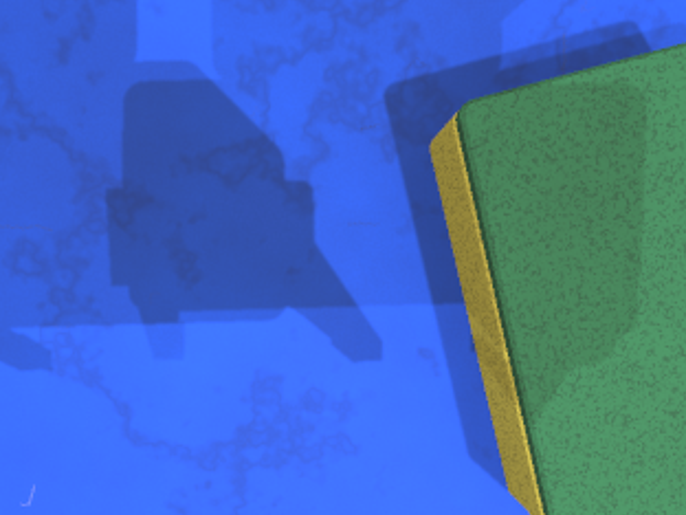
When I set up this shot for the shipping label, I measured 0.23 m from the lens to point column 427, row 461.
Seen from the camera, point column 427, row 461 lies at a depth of 0.23 m.
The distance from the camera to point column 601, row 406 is 0.186 m.
